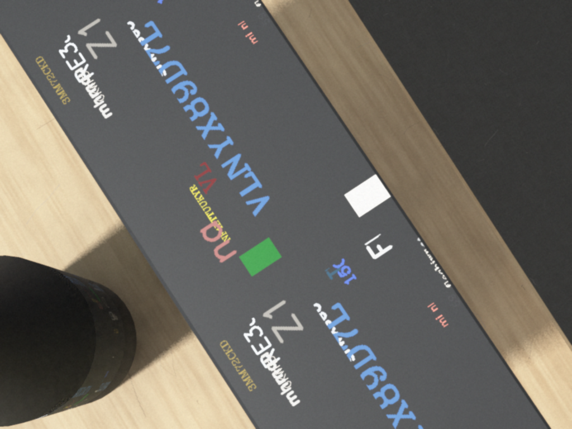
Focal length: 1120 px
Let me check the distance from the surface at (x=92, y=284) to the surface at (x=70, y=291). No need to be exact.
9 cm.
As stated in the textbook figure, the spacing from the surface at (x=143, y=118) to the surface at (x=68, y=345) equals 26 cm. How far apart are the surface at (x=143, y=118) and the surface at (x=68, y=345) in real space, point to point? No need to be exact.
26 cm.
